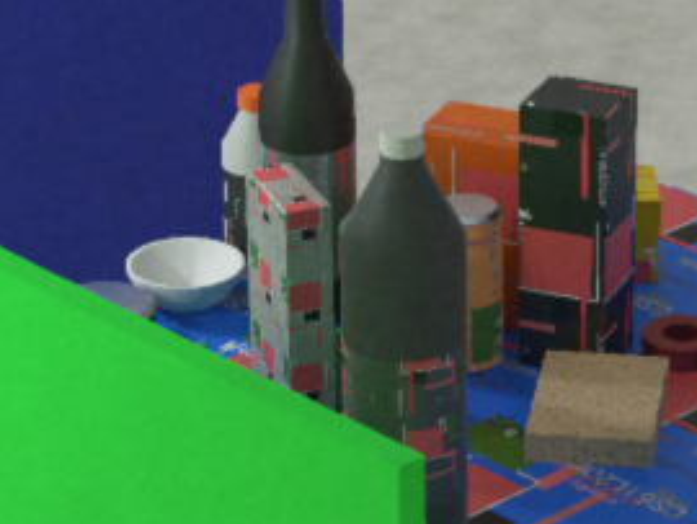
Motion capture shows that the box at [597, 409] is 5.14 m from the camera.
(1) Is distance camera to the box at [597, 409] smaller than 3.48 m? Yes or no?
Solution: No
